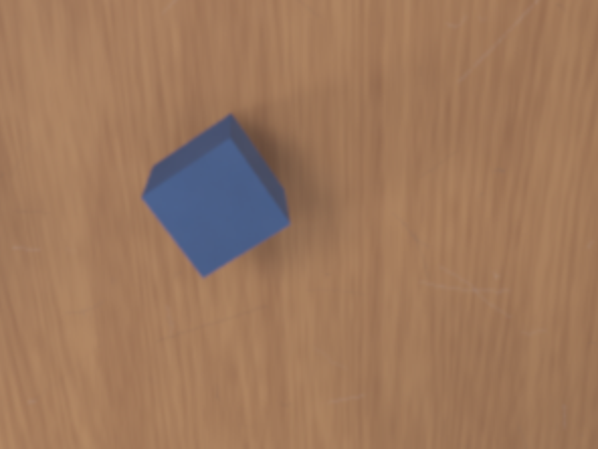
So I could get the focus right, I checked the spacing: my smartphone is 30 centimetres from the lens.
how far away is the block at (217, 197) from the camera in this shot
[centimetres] It's about 18 centimetres away.
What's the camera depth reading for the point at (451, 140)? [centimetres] About 21 centimetres from the camera.
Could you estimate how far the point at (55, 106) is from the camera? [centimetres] About 20 centimetres from the camera.
